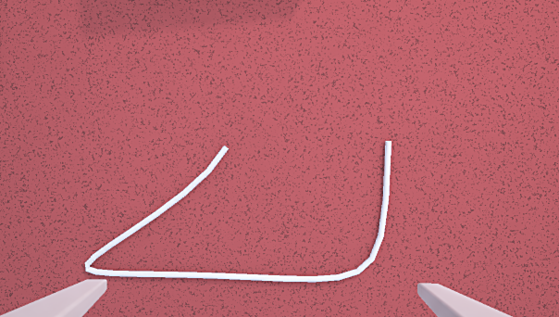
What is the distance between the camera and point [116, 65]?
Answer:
22.1 cm
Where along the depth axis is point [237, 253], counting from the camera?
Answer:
23.3 cm
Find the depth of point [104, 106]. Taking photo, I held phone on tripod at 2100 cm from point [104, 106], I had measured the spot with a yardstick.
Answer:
2100 cm can't be right. It looks like about 22.3 cm.
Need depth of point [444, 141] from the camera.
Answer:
23 cm
